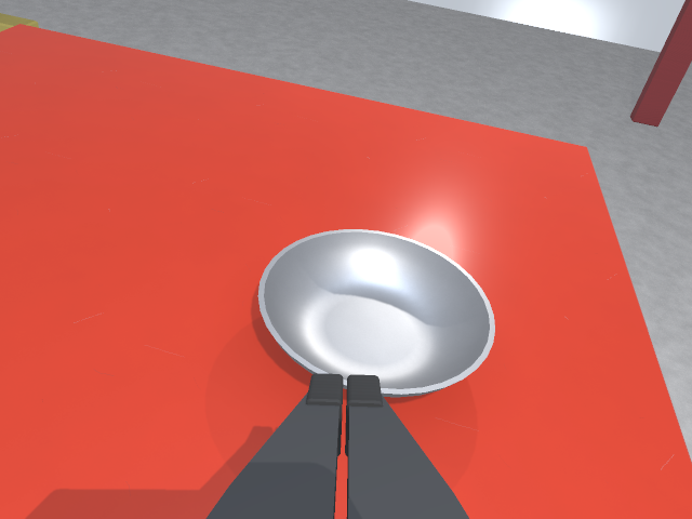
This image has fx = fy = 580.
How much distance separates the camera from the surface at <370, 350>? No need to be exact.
32cm
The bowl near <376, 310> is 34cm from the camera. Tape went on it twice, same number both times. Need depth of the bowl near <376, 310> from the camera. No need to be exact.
34cm
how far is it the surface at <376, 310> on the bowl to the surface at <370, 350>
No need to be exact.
3cm
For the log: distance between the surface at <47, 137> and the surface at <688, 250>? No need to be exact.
220cm
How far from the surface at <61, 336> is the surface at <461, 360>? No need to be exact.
21cm
